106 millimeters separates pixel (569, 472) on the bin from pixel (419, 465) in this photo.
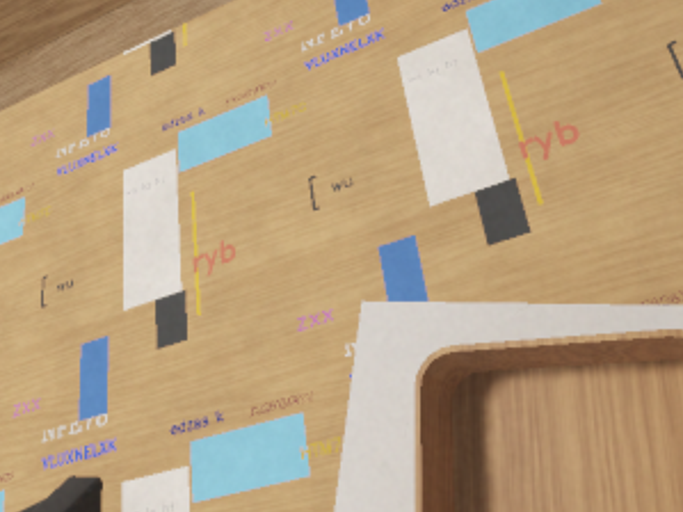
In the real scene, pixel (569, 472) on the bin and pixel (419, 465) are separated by 106 millimeters, point to point.
